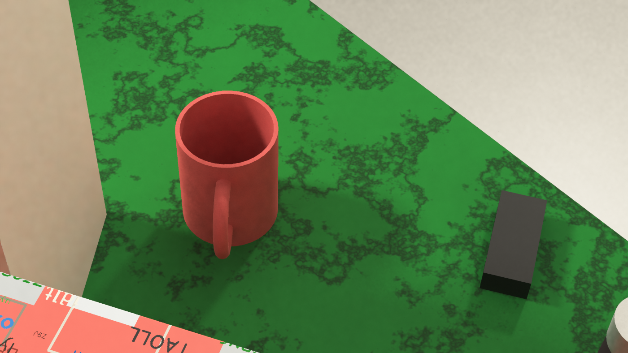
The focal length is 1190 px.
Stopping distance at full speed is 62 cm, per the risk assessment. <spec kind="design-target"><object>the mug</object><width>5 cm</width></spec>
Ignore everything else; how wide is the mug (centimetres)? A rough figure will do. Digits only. 7
